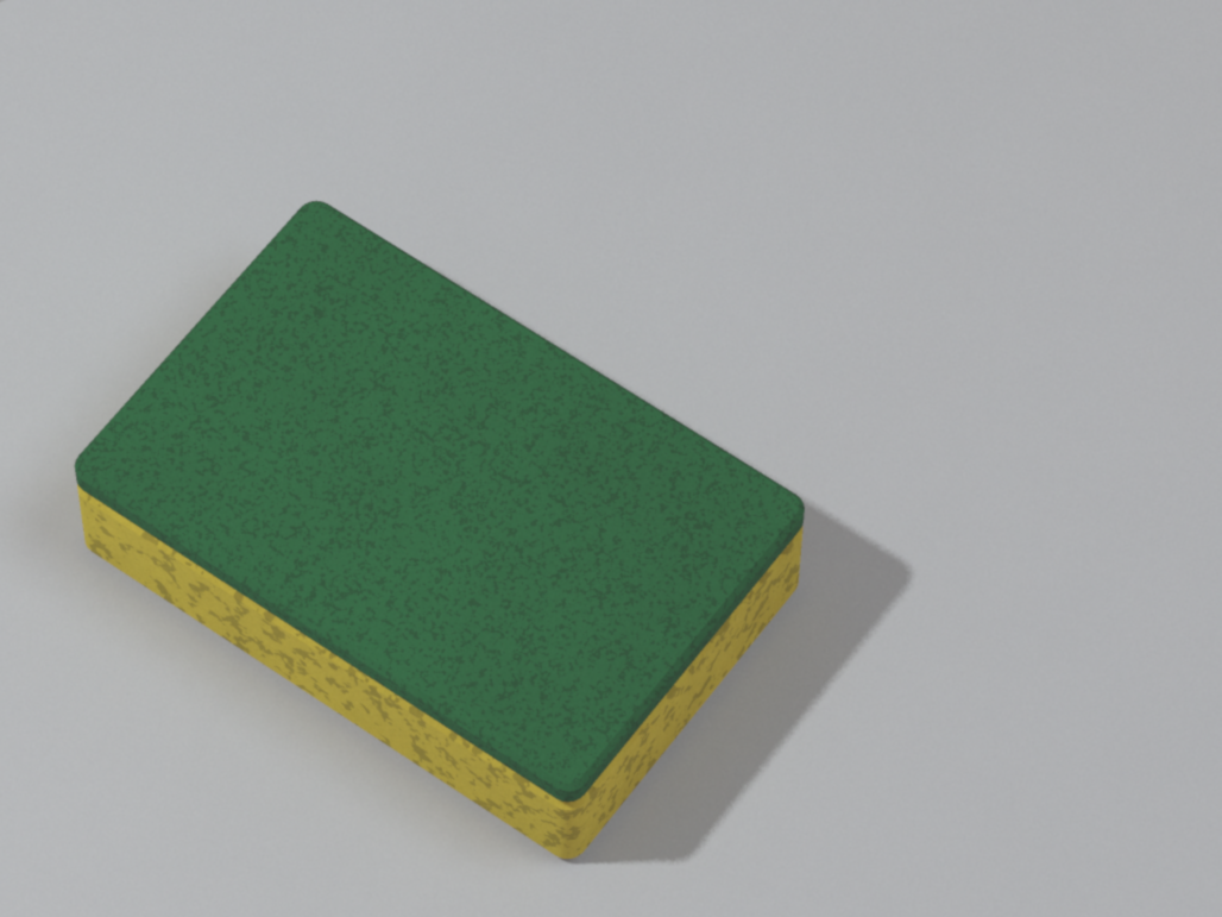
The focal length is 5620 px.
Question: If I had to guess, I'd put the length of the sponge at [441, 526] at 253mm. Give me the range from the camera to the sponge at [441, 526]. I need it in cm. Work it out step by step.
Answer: True size ≈ 11.4 cm
Edge pixels: (176, 347), (709, 696)
Size in the image = √((709 − 176)² + (696 − 347)²) = 637 px
Distance from the camera = focal length × true size ÷ size in the image = 5620 × 11.4 ÷ 637 = 100.6 cm
